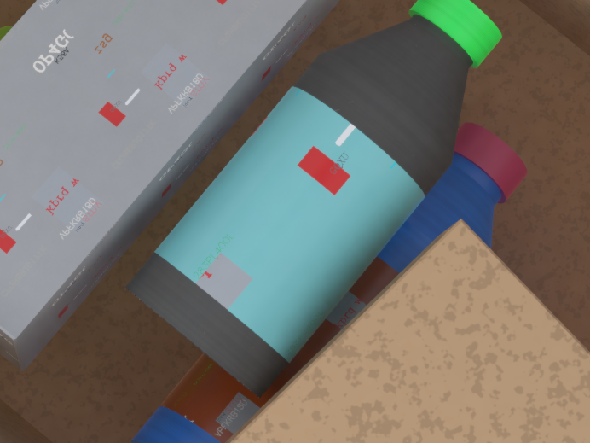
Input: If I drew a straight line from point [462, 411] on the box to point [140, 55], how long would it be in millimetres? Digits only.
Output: 162
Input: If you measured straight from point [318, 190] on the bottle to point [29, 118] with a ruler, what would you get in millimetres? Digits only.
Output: 98
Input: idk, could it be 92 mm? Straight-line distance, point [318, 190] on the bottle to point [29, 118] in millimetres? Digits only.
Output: 98
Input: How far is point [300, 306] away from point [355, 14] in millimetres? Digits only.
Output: 183
